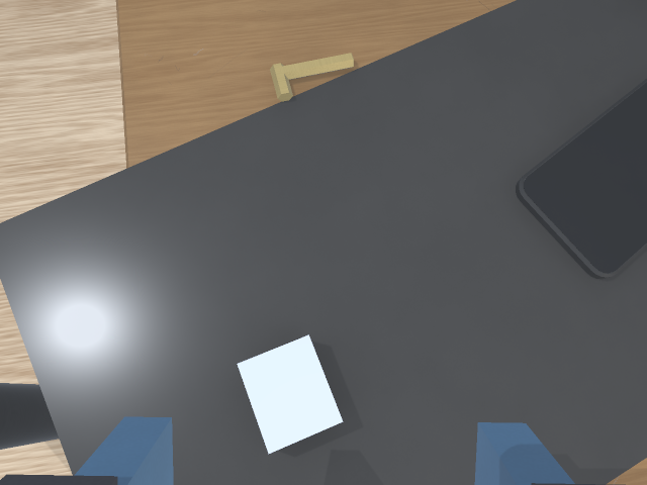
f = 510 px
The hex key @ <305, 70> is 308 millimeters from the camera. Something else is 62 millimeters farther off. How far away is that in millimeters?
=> 370 millimeters
